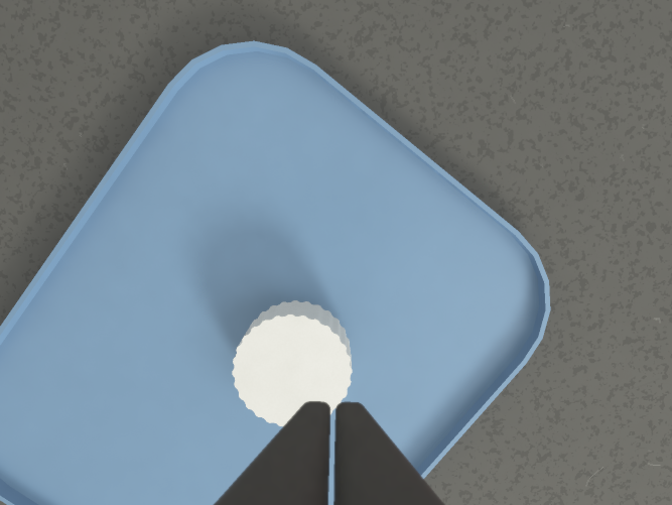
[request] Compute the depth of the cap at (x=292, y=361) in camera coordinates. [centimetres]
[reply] About 20.9cm
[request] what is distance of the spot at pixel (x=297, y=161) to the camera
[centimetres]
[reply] About 21.8cm
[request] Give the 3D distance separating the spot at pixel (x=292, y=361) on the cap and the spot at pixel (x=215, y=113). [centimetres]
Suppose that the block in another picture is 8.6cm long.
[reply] About 12.4cm
